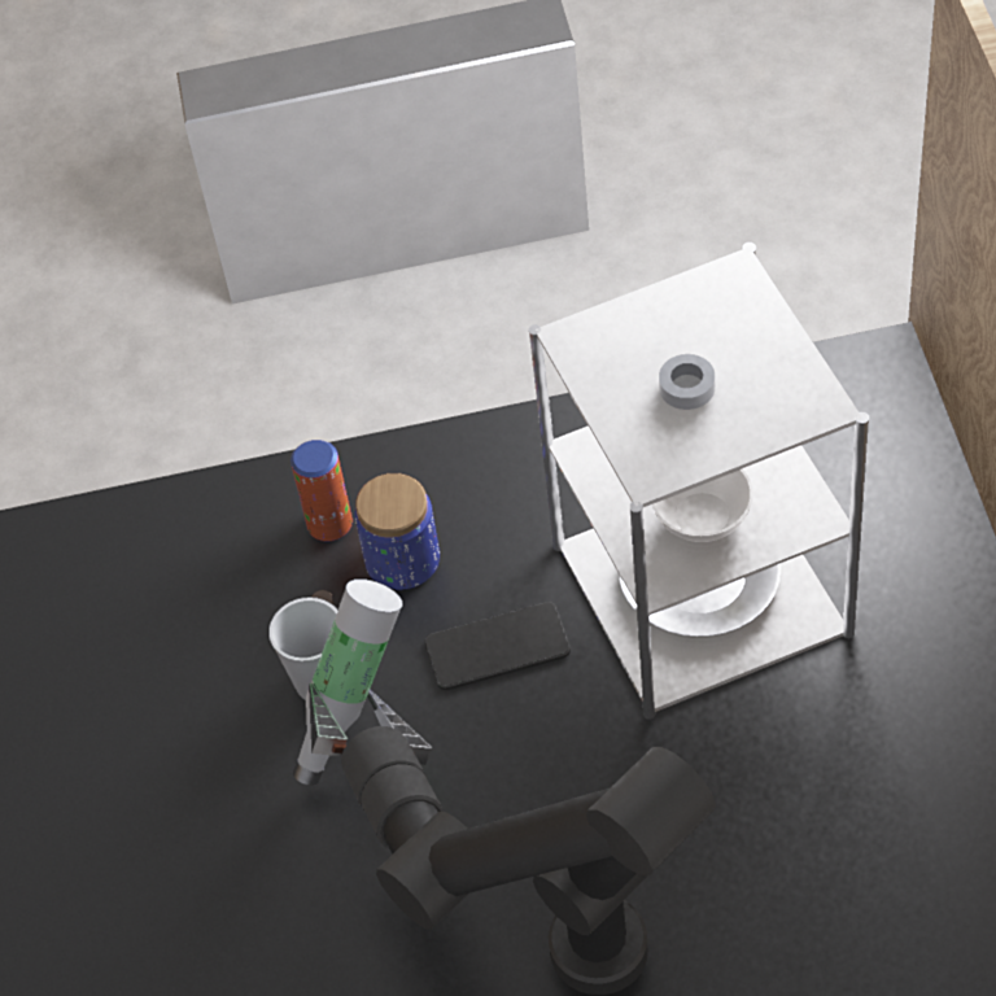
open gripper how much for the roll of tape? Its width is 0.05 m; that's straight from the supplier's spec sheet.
0.05 m

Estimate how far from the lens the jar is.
roughly 2.47 m

